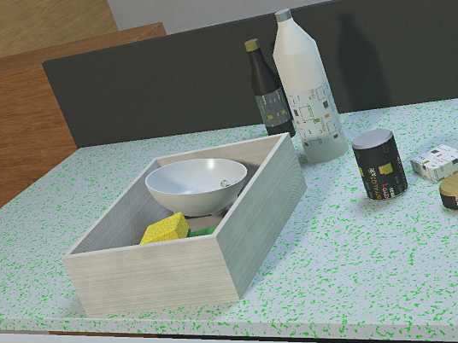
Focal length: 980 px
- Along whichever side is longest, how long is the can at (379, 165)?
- 13 cm.
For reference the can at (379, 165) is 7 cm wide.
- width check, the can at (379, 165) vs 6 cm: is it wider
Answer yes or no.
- Yes.
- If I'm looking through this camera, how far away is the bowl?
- 187 cm.
